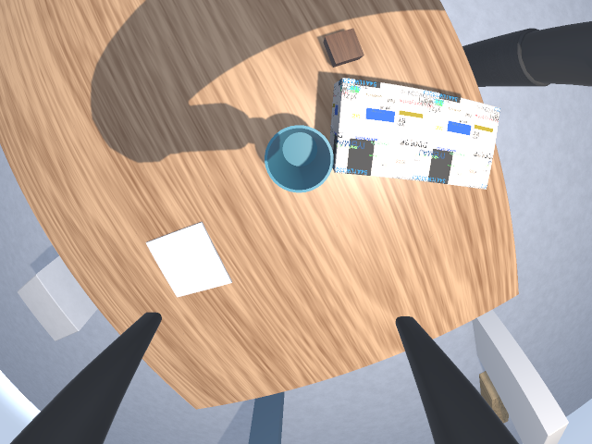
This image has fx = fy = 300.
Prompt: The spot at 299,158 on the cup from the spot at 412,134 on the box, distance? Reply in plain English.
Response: ~15 cm

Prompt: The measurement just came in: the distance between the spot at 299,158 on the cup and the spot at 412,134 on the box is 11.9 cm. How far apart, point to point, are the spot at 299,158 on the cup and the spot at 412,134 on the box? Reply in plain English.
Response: It's 11.9 cm, as stated.

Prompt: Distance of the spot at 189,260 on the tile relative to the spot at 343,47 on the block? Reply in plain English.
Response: It comes to 28.9 cm.

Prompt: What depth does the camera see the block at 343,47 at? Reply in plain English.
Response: 23.6 cm from the camera.

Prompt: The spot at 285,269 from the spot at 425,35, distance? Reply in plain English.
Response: 30.7 cm

